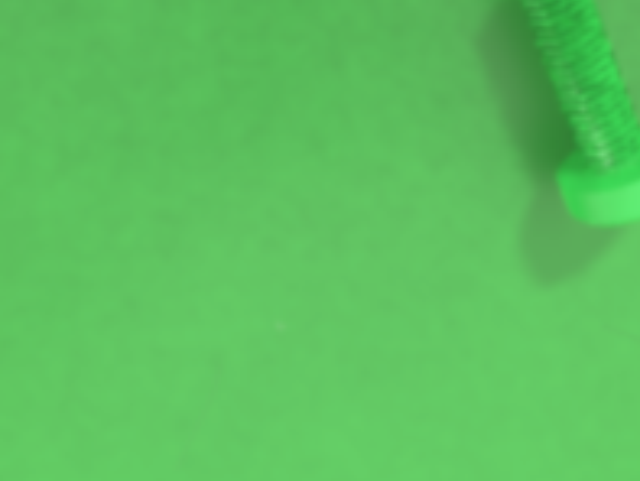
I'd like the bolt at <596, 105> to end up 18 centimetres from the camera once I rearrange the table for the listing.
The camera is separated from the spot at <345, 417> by 20 centimetres.
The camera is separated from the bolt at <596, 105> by 16 centimetres.
